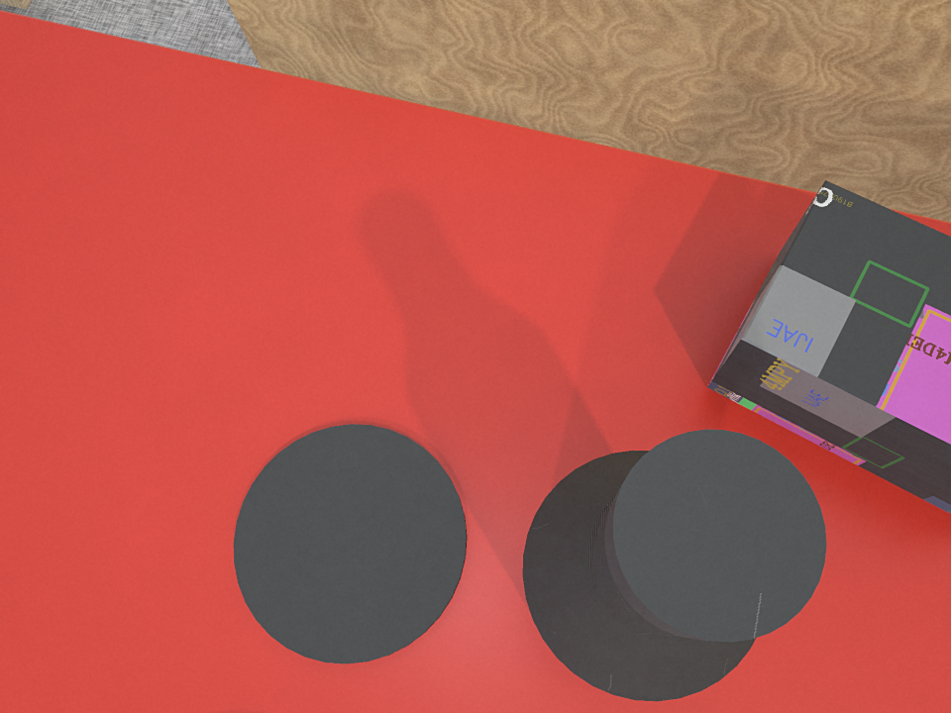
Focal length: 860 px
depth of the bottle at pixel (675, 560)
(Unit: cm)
12.3
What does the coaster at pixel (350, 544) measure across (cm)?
9.6
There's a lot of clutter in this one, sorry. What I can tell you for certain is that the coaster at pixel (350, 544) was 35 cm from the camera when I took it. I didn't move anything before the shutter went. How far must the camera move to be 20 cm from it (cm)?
15
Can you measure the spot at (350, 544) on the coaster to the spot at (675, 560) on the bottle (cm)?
24.6
